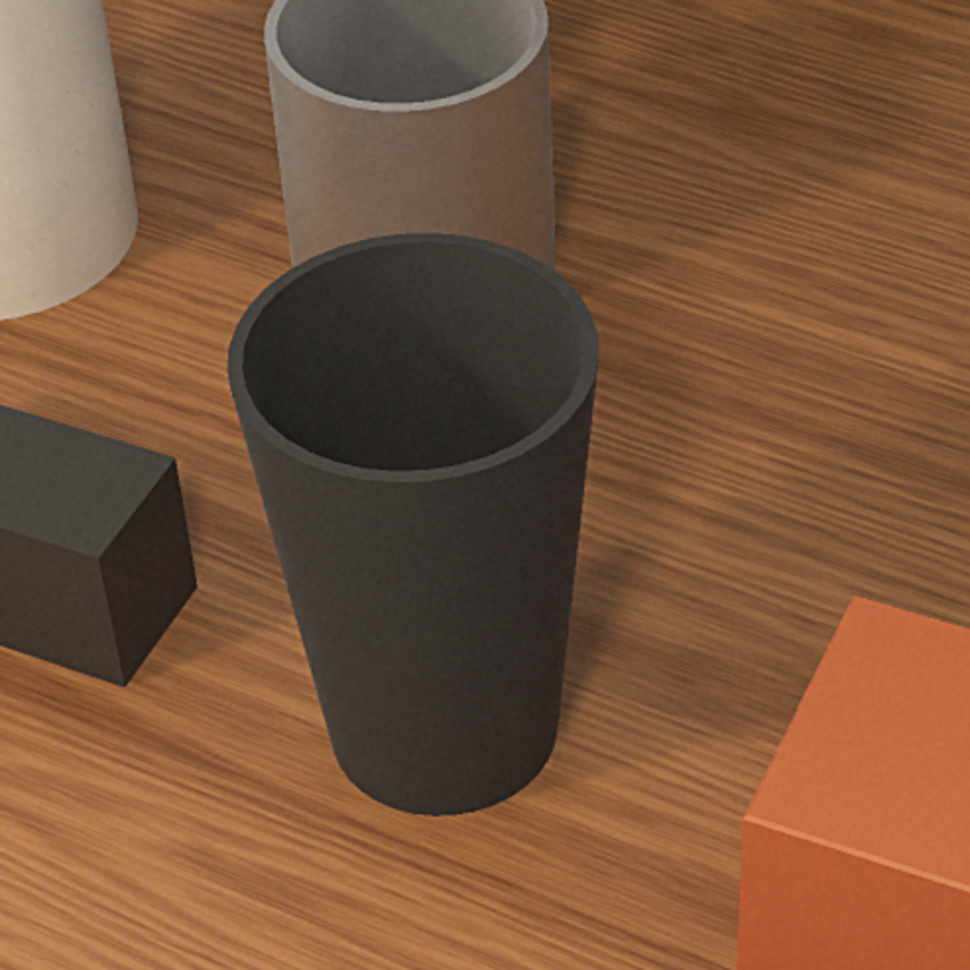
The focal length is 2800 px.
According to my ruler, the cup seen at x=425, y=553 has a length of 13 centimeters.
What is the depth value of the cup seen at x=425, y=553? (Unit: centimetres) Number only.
55.7
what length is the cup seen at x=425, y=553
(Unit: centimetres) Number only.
13
